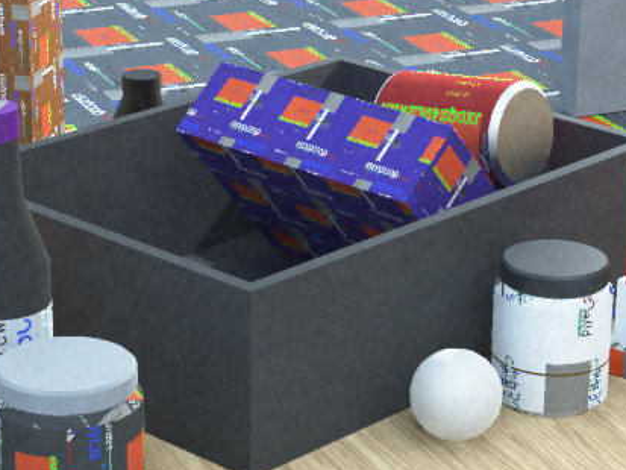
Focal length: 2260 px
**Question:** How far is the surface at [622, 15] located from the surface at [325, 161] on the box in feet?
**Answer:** 8.5

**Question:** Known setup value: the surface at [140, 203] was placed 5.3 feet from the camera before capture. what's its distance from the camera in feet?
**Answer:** 5.3

